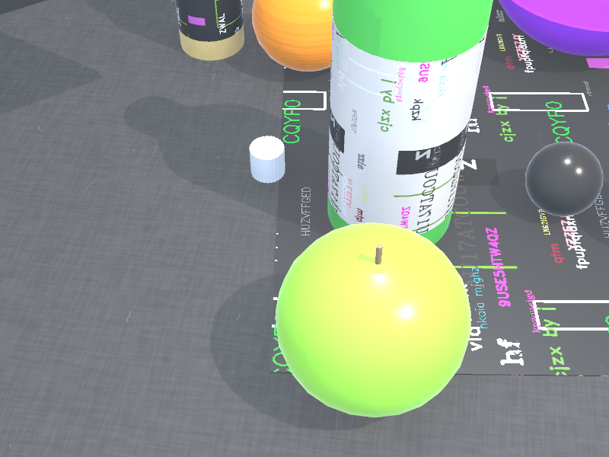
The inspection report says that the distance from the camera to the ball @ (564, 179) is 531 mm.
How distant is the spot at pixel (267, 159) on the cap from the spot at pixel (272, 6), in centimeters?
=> 12.9
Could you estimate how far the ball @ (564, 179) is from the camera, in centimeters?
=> 53.1
